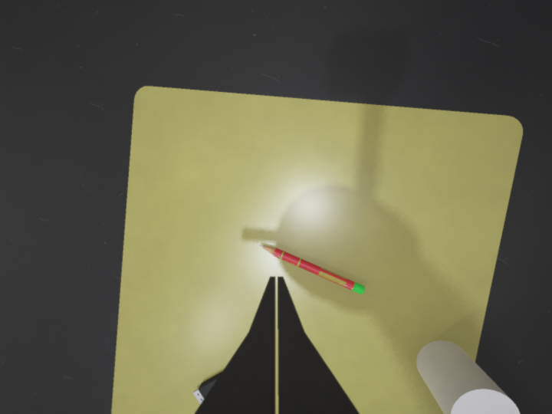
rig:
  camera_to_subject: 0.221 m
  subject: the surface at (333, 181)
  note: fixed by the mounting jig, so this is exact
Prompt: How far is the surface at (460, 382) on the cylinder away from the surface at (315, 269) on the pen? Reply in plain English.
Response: Straight line: 0.127 m.

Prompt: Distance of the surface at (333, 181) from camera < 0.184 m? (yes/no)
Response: No

